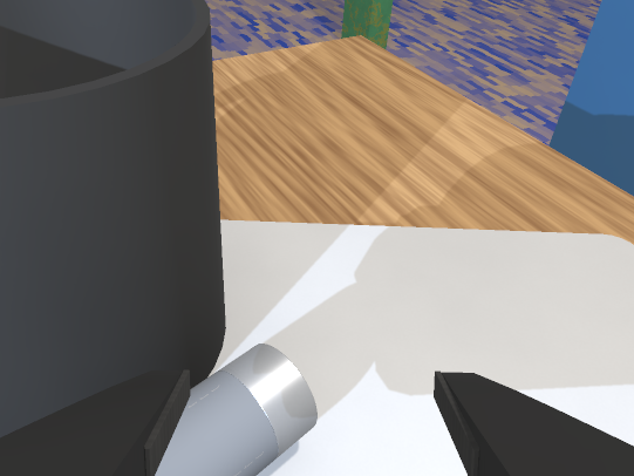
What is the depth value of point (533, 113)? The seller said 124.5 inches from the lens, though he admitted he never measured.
Somewhere near 89.7 inches.

